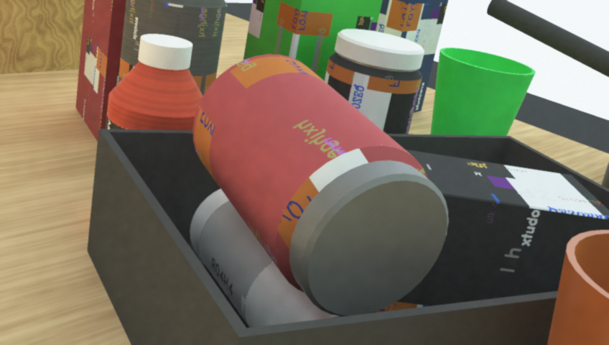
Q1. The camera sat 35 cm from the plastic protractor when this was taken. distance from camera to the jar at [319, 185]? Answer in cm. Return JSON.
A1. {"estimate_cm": 30.3}

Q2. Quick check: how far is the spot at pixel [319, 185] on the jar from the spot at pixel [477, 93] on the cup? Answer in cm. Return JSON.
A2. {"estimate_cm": 40.8}

